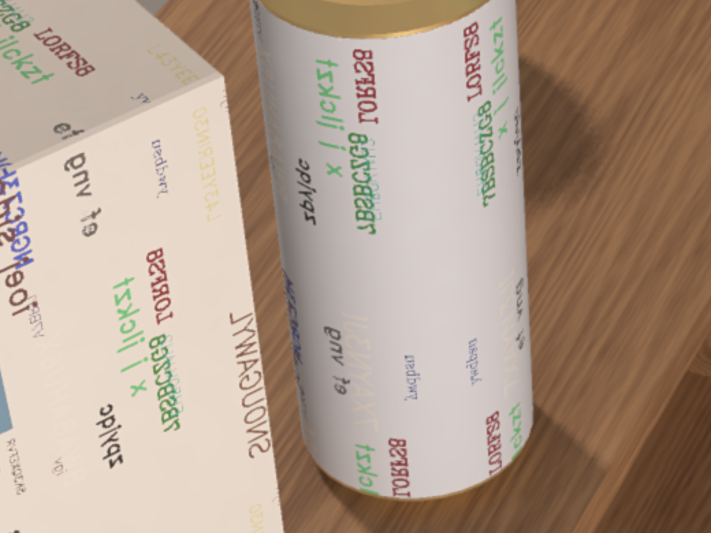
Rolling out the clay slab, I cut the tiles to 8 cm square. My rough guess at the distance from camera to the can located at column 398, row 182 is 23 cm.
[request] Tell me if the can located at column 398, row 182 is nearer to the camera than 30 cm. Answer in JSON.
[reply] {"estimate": false}
